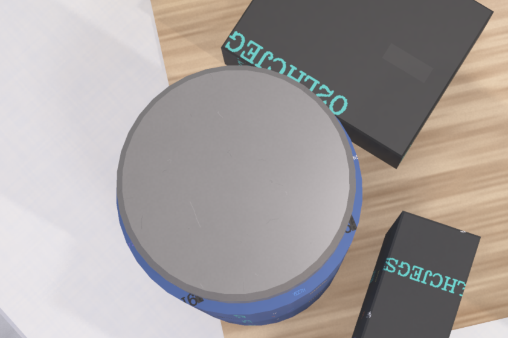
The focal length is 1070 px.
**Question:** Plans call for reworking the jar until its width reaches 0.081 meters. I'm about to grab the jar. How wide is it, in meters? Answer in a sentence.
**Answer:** In reality, the jar is 0.076 meters wide.

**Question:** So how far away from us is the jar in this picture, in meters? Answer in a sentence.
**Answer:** Measured from the camera, the jar is 0.315 meters away.

